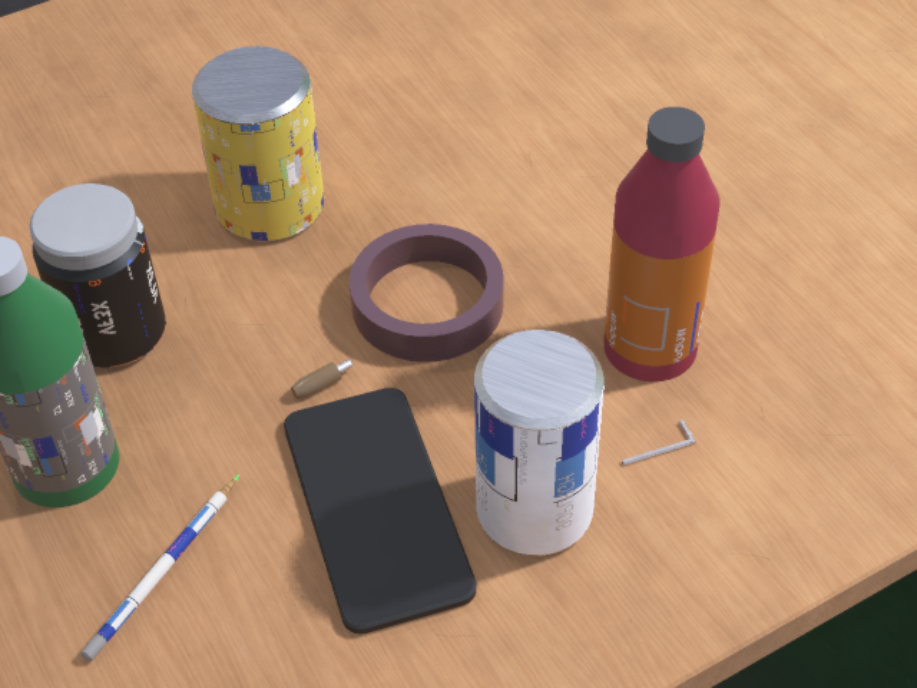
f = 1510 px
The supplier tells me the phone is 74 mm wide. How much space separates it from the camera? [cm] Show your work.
Real size ≈ 7.4 cm (as stated)
Endpoints: (314, 528), (440, 489)
Apparent size = √((440 - 314)² + (528 - 489)²) = 132 px
Distance from the camera = focal length · real size / apparent size = 1510 · 7.4 / 132 = 84.7 cm
